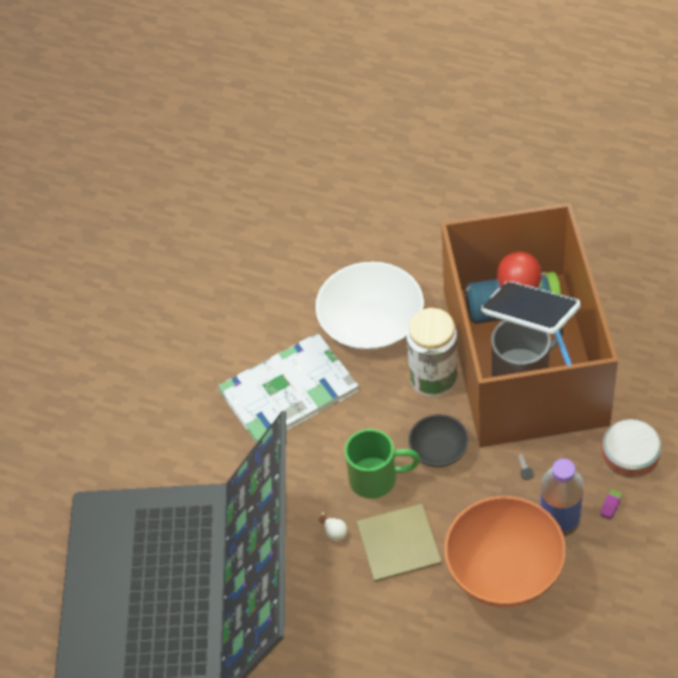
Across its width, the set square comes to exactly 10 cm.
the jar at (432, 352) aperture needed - 7 cm
